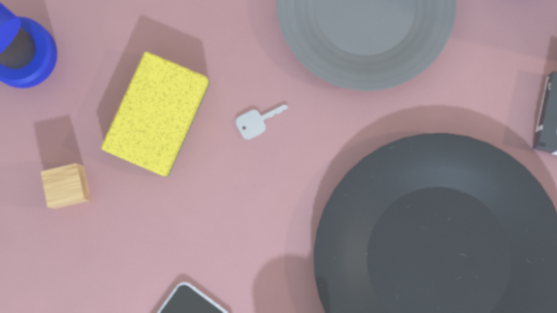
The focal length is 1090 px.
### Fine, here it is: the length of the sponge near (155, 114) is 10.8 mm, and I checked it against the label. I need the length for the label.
It looks closer to 10.8 cm, so I'd double-check that 10.8 mm.

